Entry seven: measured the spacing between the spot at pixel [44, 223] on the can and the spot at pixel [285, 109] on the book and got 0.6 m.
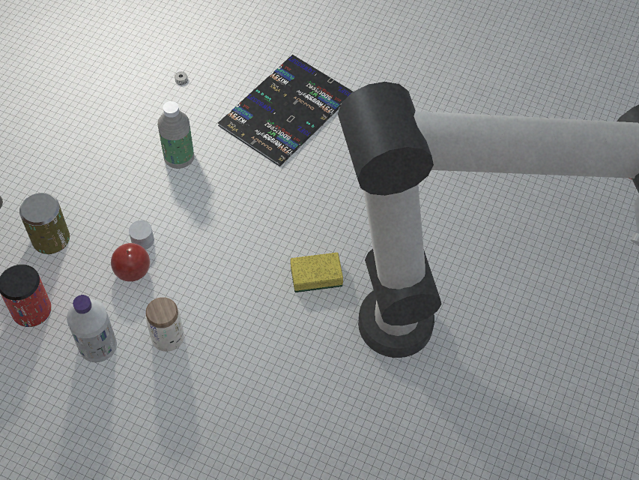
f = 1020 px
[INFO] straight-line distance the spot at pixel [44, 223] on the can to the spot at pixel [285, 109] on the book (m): 0.6
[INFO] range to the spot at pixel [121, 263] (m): 2
